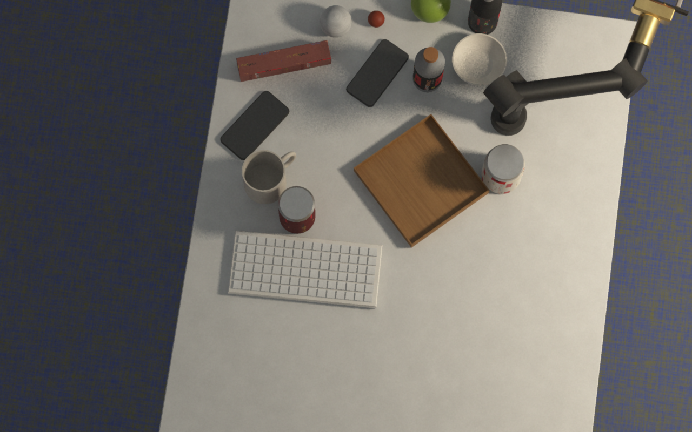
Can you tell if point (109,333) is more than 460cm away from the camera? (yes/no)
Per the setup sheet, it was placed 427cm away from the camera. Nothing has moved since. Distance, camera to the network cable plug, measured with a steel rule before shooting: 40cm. No.
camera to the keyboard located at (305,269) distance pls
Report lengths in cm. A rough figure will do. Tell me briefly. 370cm from the camera.
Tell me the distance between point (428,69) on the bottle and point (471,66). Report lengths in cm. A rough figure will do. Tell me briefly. 15cm
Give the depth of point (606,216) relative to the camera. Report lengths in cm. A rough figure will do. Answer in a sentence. That's 374cm.
